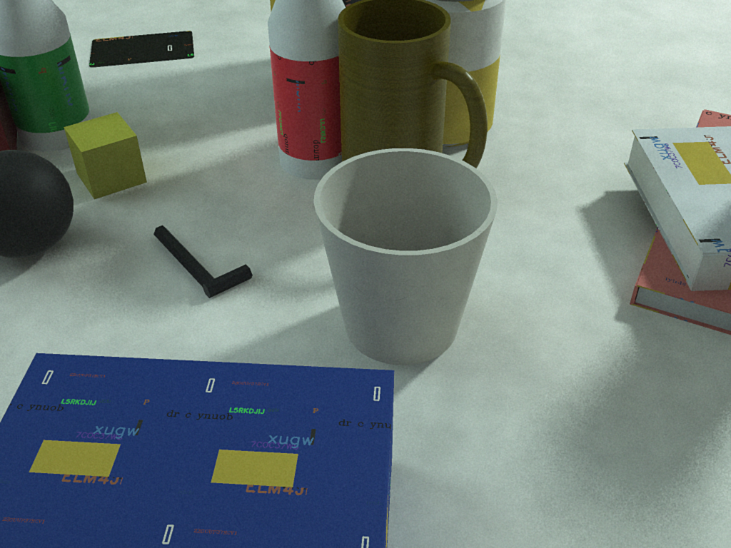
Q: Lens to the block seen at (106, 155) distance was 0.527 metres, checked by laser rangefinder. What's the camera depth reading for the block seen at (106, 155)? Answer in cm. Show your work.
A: Distance ≈ 52.7 cm (as stated)
Answer: 52.7 cm
